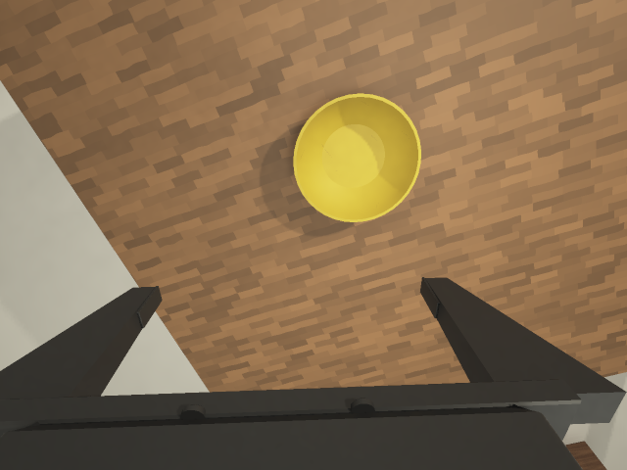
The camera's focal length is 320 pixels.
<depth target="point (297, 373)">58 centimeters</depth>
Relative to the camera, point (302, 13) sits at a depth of 35.9 centimeters.
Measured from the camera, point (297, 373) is 58 centimeters away.
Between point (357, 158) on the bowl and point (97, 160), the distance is 34 centimeters.
